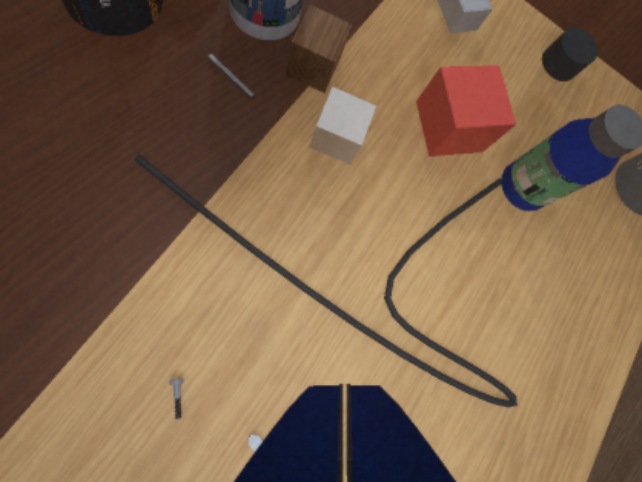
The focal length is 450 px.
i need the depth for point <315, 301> 31.3 centimeters
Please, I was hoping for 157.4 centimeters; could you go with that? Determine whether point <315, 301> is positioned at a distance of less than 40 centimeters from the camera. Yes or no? Yes
